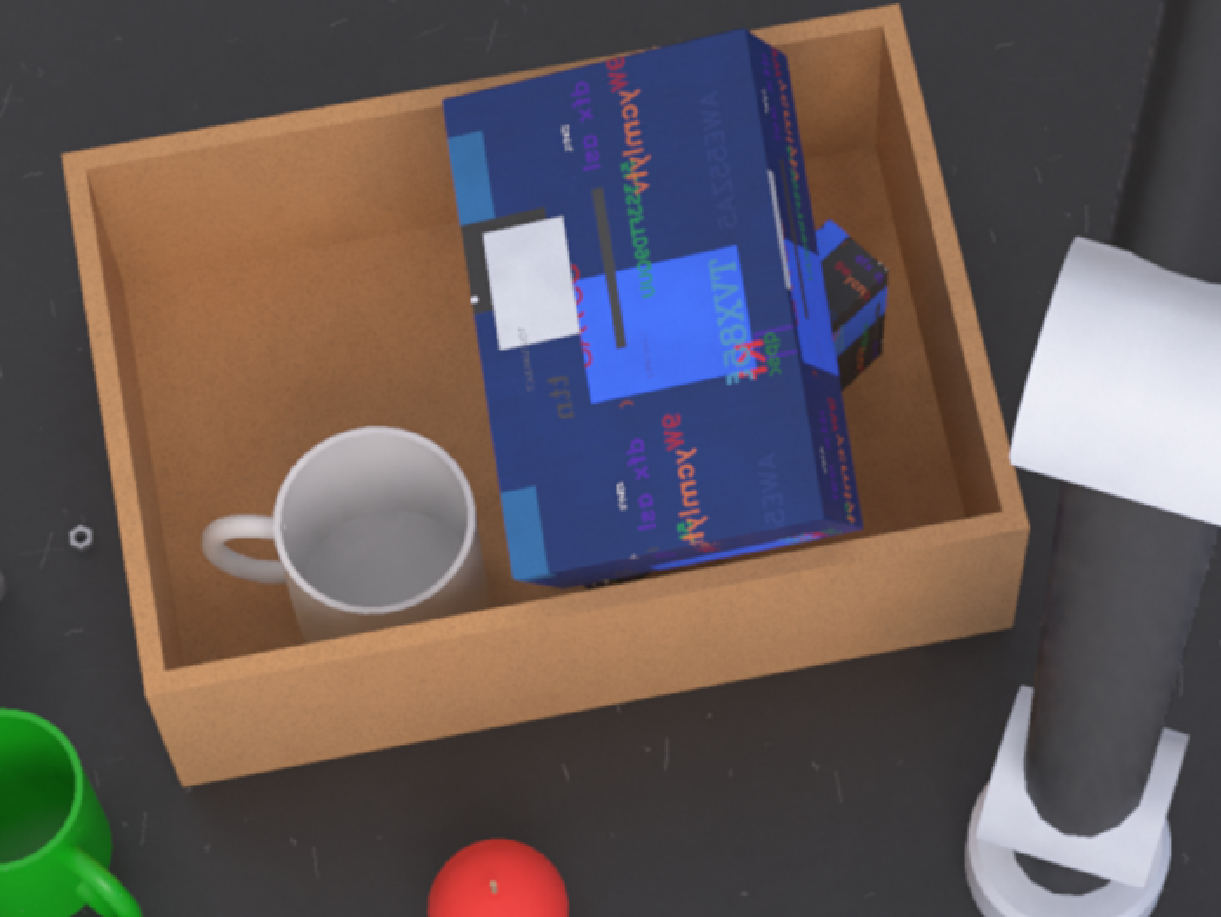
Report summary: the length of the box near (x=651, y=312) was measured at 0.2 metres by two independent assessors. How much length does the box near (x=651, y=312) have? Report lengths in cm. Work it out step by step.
Real size = 20.0 cm (your figure)
So the length is 20.0 cm.
